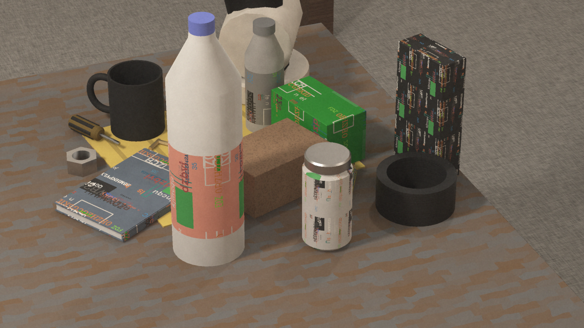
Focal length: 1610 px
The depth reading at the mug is 2.15 m.
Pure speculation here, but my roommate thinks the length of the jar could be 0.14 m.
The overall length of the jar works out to 0.13 m.
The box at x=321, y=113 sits 2.09 m from the camera.
